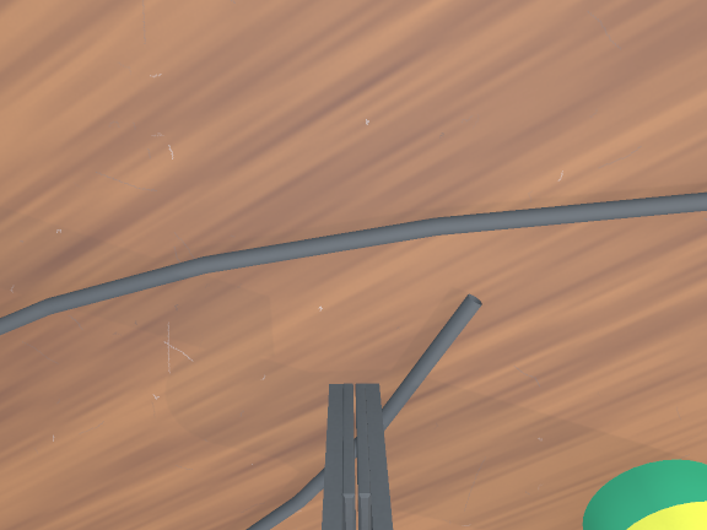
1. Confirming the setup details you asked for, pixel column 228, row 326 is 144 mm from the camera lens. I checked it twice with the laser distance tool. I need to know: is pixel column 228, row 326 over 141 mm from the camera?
Yes
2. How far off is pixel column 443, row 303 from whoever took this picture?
Approximately 141 mm
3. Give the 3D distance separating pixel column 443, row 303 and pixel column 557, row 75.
Approximately 63 mm
